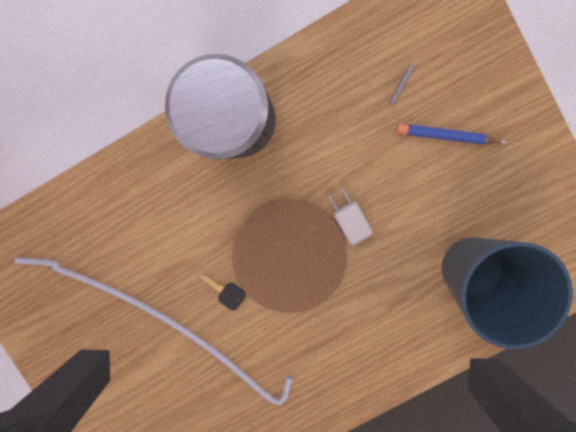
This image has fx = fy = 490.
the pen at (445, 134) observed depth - 42 centimeters.
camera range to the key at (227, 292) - 45 centimeters.
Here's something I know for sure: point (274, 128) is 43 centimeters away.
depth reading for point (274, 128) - 43 centimeters.
